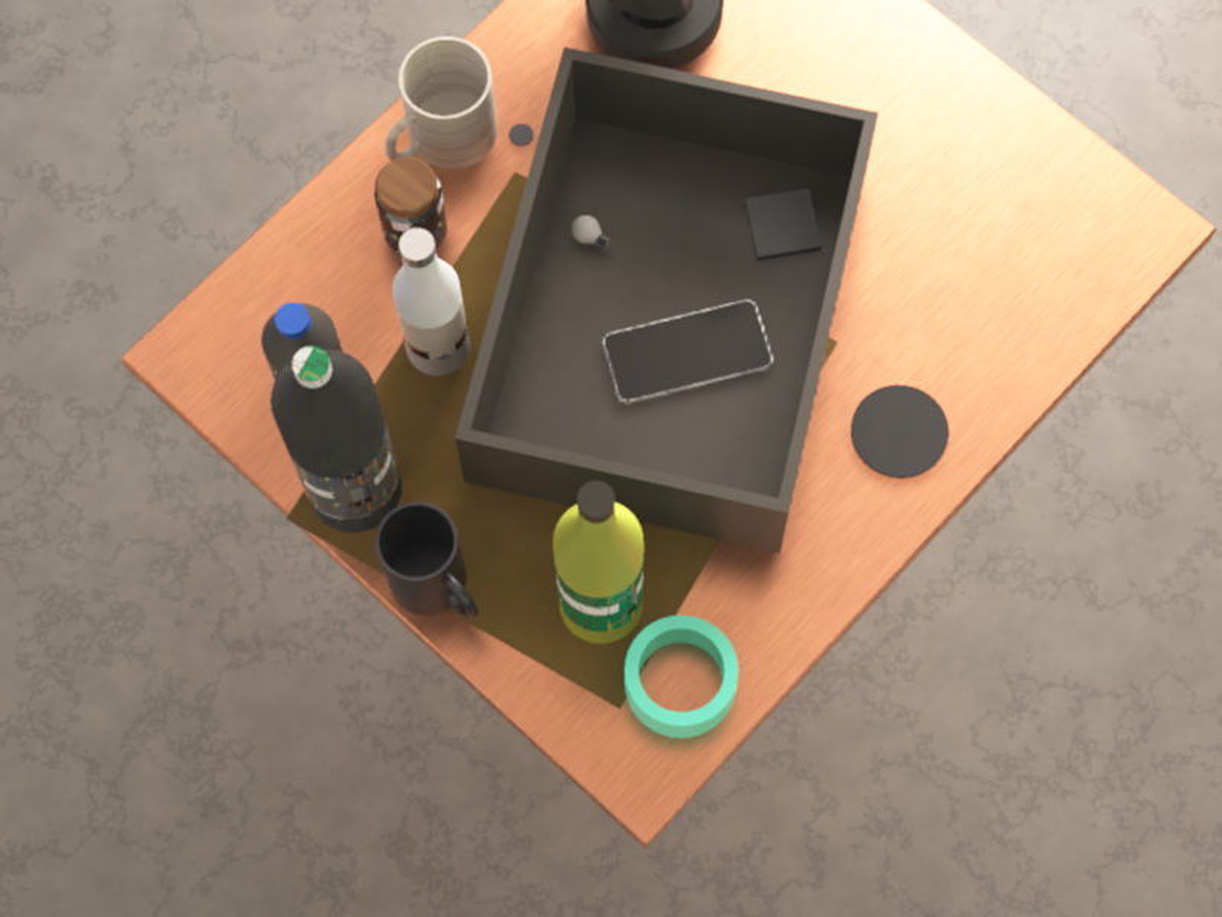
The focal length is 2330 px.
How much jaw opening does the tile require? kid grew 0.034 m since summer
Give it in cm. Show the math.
Depth: about 223.4 cm
Opposite edges: (753, 229), (814, 219)
Apparent size = sqrt((814 - 753)^2 + (229 - 219)^2) = 62 px
Real size = depth * apparent size / focal length = 223.4 * 62 / 2330 = 5.9 cm
